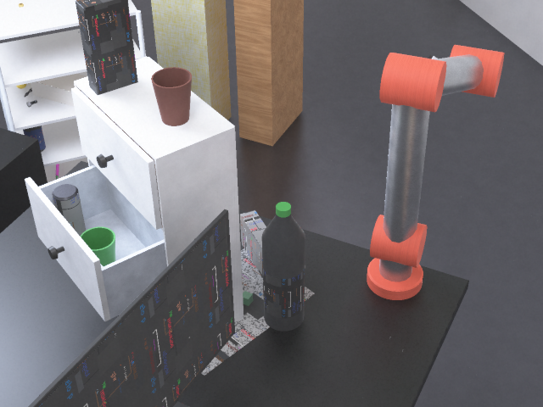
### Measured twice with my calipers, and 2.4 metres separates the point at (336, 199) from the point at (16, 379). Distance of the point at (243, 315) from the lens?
~2.17 metres

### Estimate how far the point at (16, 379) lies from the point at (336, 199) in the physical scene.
2.4 metres

